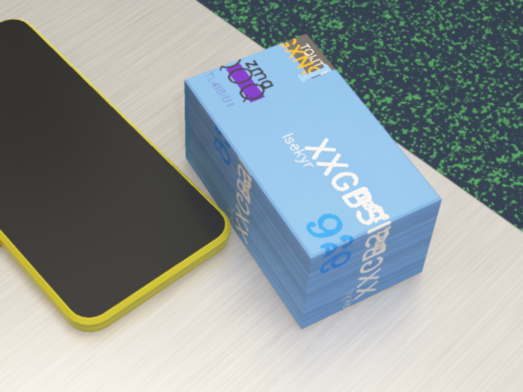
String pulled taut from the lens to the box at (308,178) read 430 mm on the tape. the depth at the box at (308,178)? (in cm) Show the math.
Depth = 43.0 cm, as given
So the depth is 43.0 cm.
